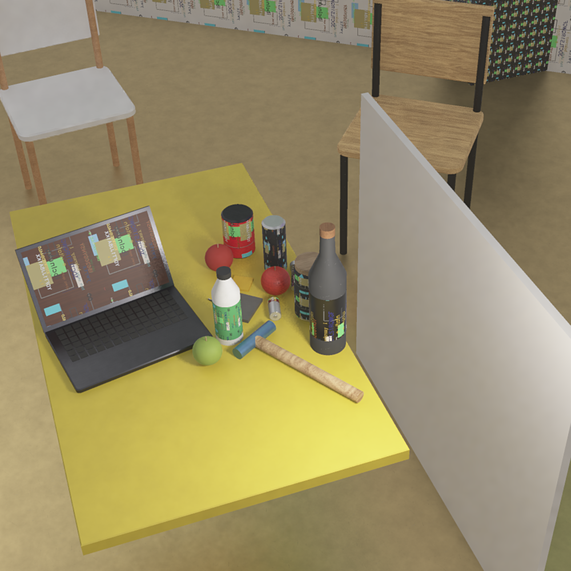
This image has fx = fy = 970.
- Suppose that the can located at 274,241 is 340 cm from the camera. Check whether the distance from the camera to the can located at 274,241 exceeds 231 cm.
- yes
